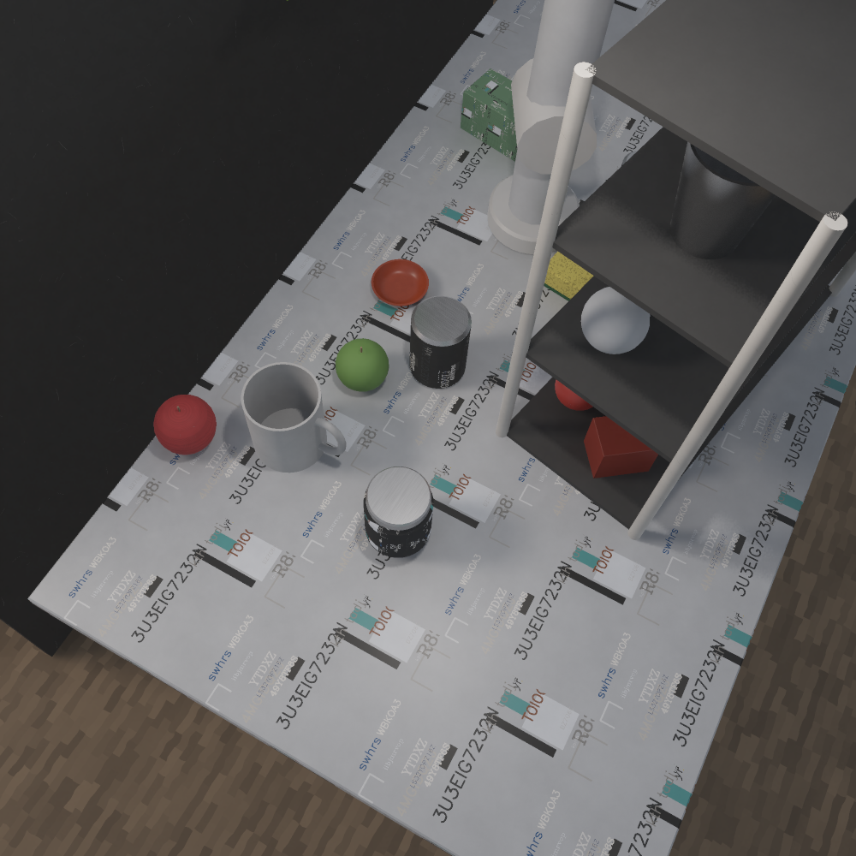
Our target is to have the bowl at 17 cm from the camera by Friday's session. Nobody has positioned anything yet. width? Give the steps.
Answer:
Distance from the camera ≈ 126.0 cm
Endpoints: (371, 282), (428, 282)
Size in the image = 428 − 371 = 57 px
Focal length ≈ 920 px
Real size = distance from the camera × size in the image / focal length = 126.0 × 57 / 920 = 7.8 cm
